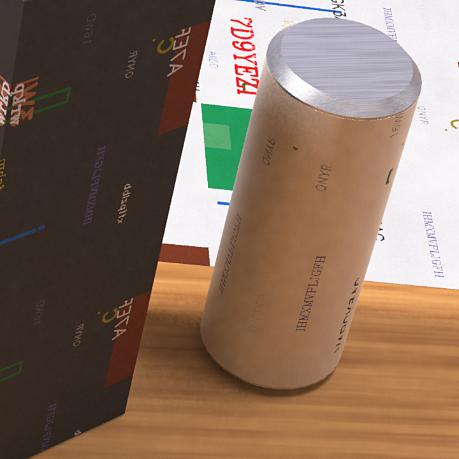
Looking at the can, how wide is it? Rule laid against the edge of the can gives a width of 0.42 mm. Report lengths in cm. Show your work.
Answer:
0.42 mm can't be right, so I'll go by the picture.
Depth ≈ 75.9 cm
Edges: (234, 186), (381, 222)
Apparent size = √((381 - 234)² + (222 - 186)²) = 151 px
Focal length ≈ 2210 px
Actual size = depth × apparent size / focal length = 75.9 × 151 / 2210 = 5.2 cm
